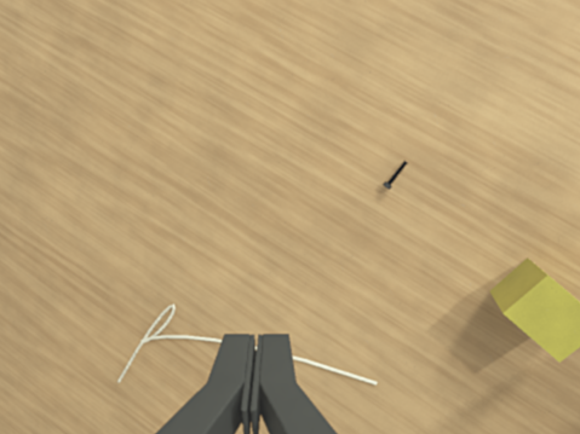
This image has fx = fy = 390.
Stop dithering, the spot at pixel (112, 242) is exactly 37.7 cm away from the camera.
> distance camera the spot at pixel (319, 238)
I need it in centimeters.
32 cm
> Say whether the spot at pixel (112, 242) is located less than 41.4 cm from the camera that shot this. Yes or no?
yes
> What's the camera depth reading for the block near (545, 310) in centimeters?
24.3 cm
